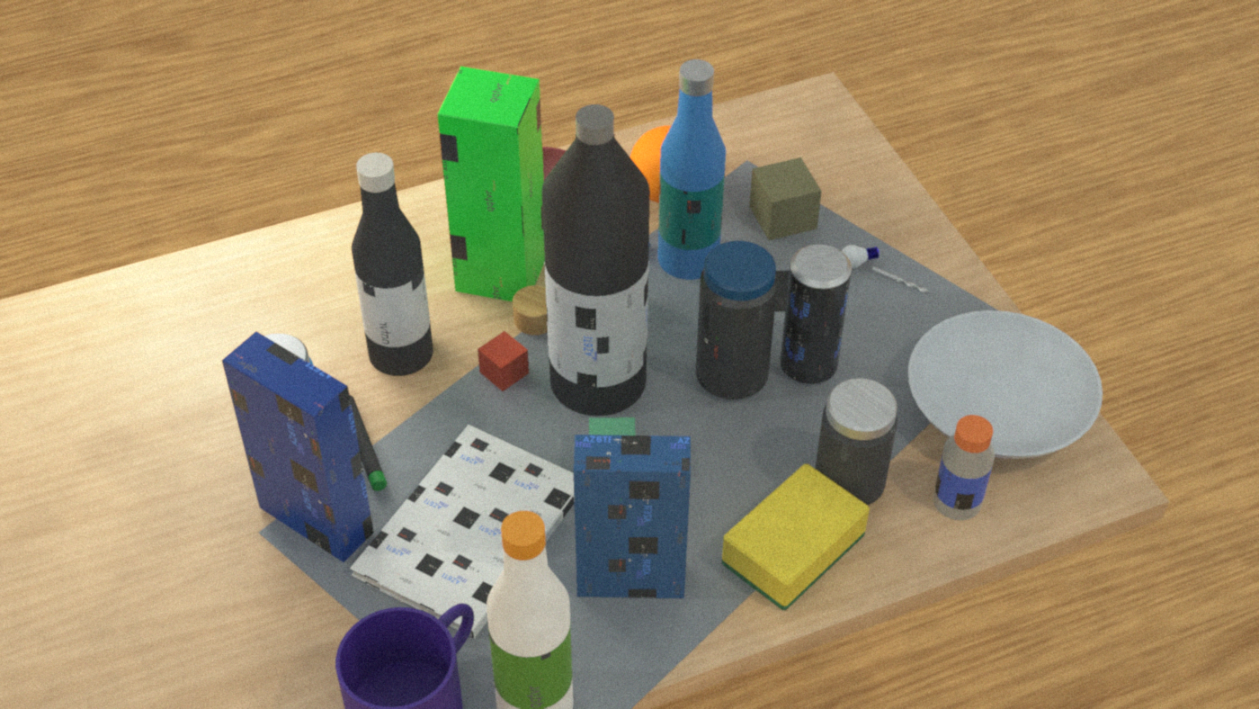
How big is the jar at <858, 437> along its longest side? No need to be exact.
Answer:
The overall length of the jar at <858, 437> works out to 10 centimetres.
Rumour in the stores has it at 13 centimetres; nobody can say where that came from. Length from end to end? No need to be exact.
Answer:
Along its longest axis, the jar at <858, 437> measures 10 centimetres.
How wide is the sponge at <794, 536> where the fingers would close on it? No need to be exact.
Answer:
In reality, the sponge at <794, 536> is 8 centimetres wide.
